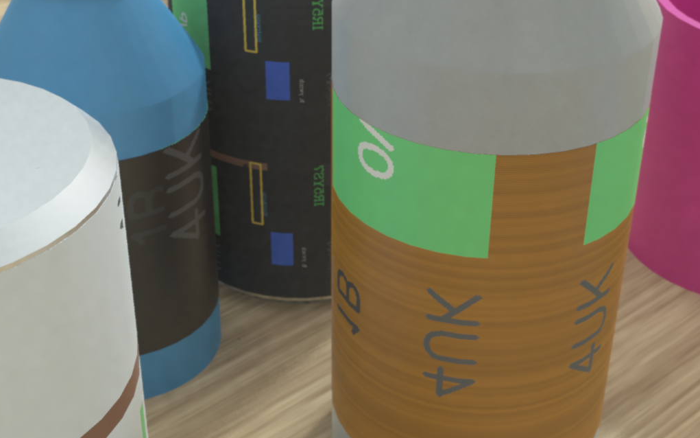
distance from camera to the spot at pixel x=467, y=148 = 224 millimetres
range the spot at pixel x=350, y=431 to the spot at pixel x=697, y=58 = 145 millimetres
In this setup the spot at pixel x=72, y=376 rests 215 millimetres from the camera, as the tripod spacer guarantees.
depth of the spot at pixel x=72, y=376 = 215 millimetres
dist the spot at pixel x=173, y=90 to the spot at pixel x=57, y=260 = 103 millimetres
